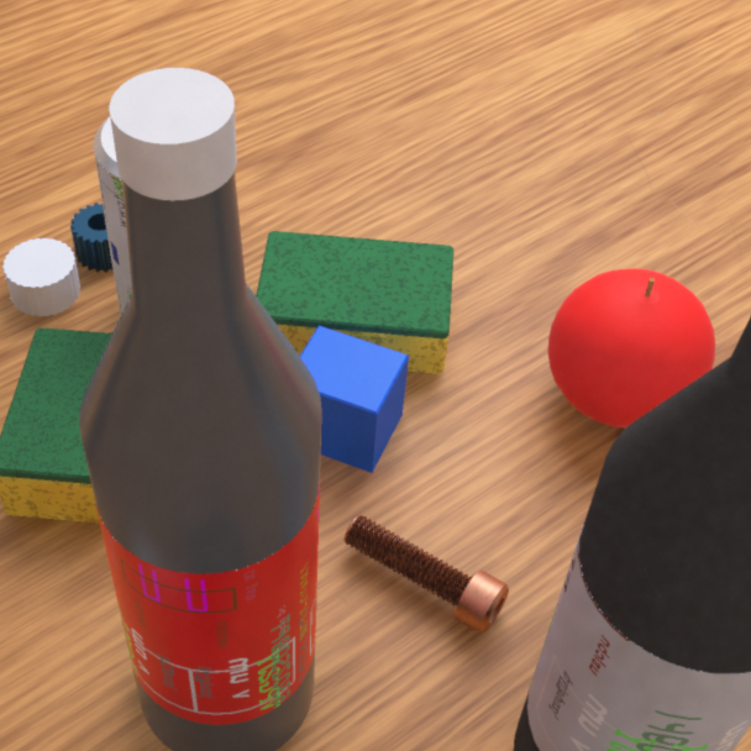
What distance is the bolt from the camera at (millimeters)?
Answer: The bolt sits about 533 mm away.
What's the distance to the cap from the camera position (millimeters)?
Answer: 648 mm, roughly.
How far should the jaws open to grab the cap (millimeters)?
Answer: Around 38 mm across.
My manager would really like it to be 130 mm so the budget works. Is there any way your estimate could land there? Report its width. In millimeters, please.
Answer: Somewhere near 38 mm.
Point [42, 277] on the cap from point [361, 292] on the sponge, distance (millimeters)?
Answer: Approximately 173 mm.
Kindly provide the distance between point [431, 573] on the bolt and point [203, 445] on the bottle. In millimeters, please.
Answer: About 219 mm.
